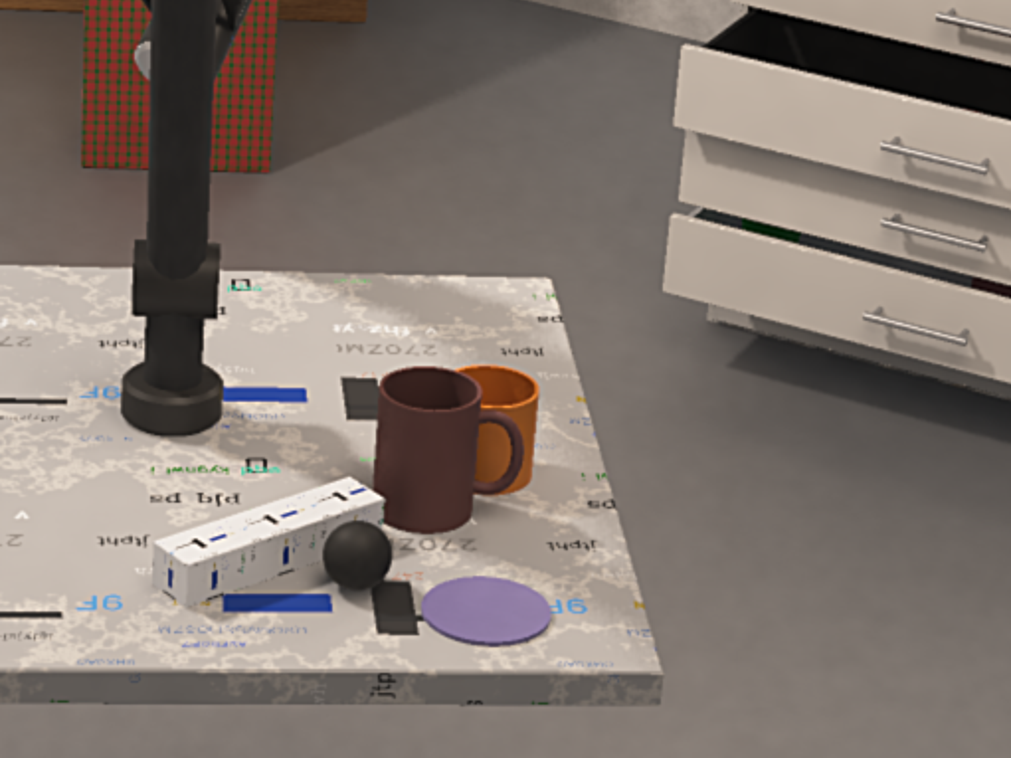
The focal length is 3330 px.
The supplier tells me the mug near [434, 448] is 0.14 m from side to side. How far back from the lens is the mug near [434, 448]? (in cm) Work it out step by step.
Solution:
True size ≈ 14.0 cm (as stated)
Edges: (377, 447), (523, 456)
Apparent size = √((523 − 377)² + (456 − 447)²) = 146 px
Depth = focal length × true size / apparent size = 3330 × 14.0 / 146 = 319.3 cm
